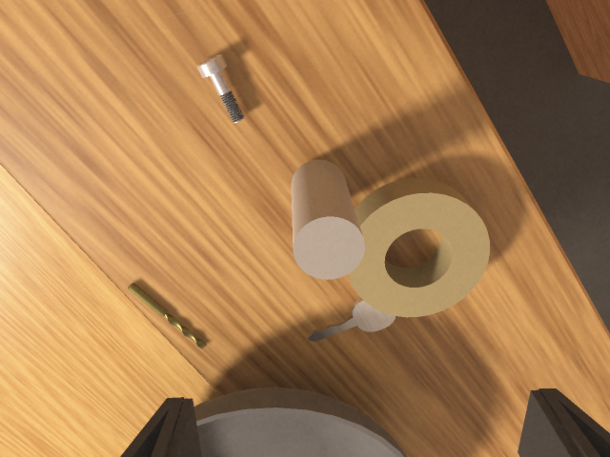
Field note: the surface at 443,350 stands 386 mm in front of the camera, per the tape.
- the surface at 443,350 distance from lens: 386 mm
